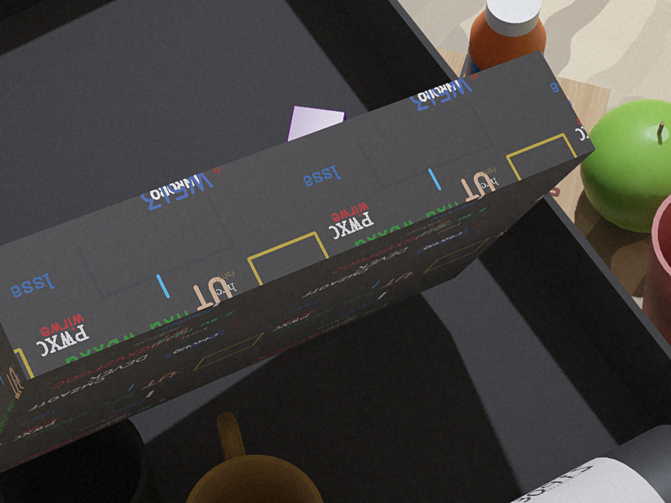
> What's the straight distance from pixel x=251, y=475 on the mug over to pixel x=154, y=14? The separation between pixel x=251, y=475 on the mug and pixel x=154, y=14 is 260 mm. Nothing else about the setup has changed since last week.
260 mm
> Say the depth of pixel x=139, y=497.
596 mm
